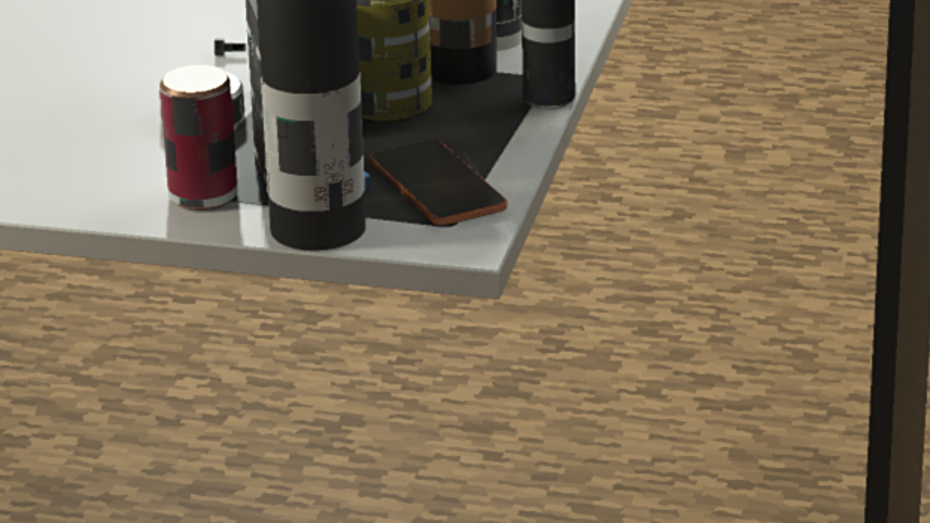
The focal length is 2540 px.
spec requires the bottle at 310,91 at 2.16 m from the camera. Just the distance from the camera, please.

2.22 m

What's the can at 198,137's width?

0.06 m

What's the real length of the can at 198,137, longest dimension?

0.13 m

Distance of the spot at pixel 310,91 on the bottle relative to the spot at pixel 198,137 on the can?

0.16 m

